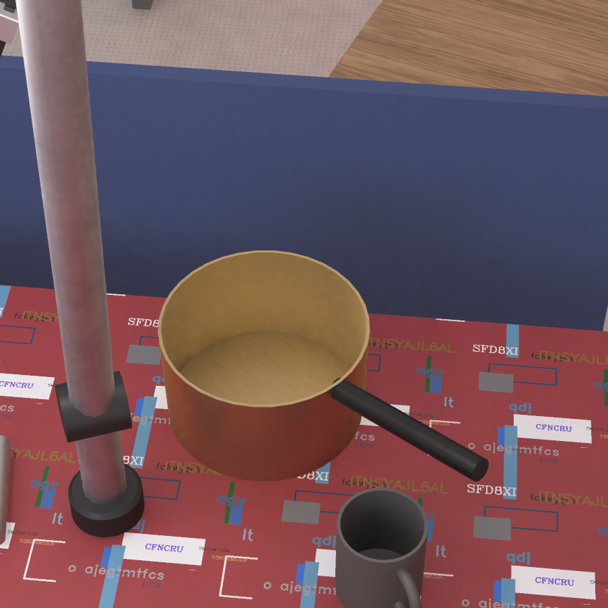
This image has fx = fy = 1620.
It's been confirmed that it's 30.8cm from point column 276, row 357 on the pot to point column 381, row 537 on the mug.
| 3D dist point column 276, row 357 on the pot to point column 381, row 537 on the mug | 30.8cm |
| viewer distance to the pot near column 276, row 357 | 199.6cm |
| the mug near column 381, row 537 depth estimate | 178.7cm |
